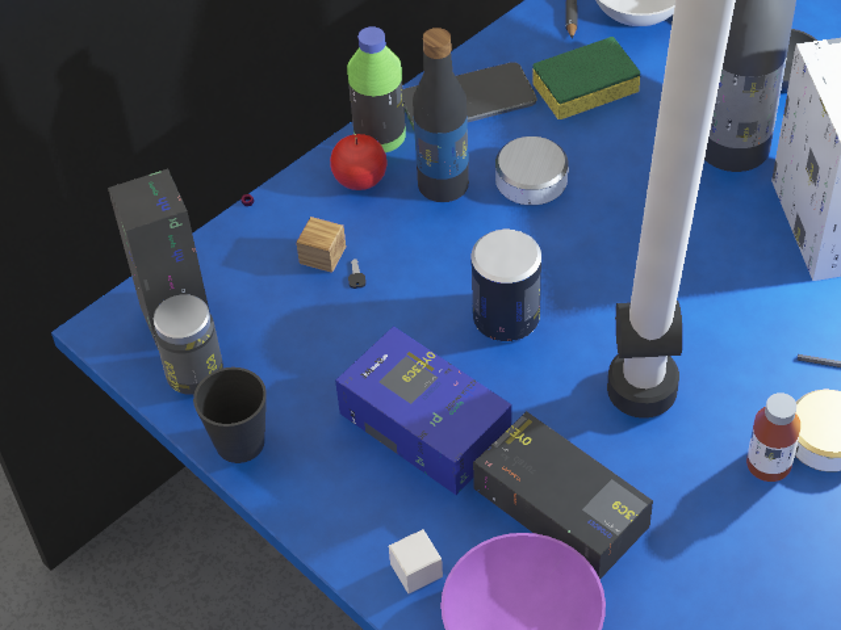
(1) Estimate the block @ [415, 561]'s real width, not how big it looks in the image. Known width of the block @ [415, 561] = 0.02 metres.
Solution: 0.02 metres
